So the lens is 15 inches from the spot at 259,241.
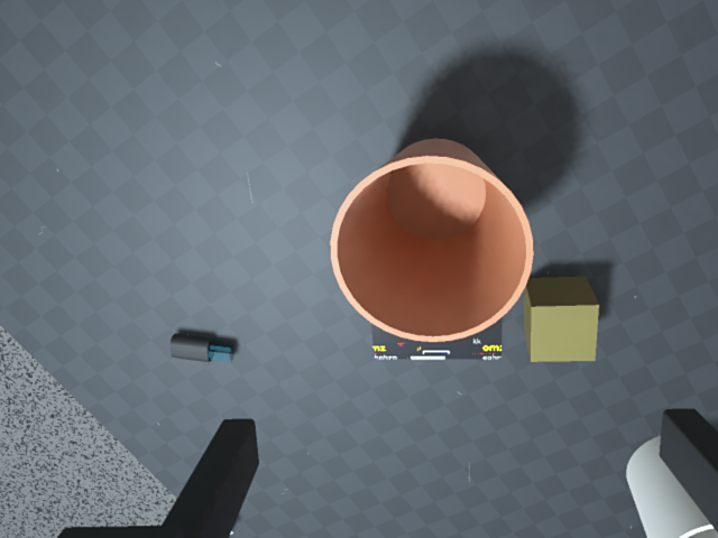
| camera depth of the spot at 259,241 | 15 inches |
